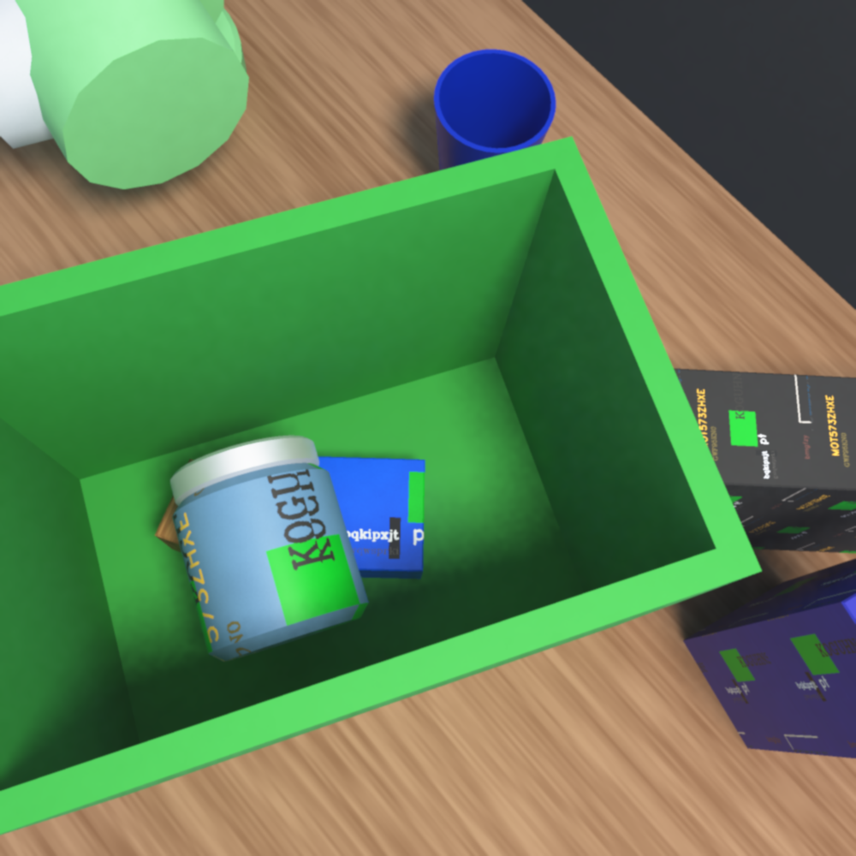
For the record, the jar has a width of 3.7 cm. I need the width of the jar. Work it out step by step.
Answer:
True span = 3.7 cm (given)
No estimate is needed, so the answer is 3.7 cm.
